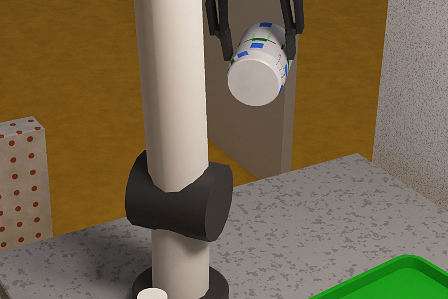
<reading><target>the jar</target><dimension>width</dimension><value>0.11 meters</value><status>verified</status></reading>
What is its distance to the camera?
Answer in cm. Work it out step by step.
Actual span ≈ 11.0 cm (from the question)
Opposite edges: (233, 53), (287, 75)
Span in pixels = √((287 - 233)² + (75 - 53)²) = 58 px
Focal length ≈ 930 px
Distance from the camera = focal length × actual span / span in pixels = 930 × 11.0 / 58 = 176.4 cm
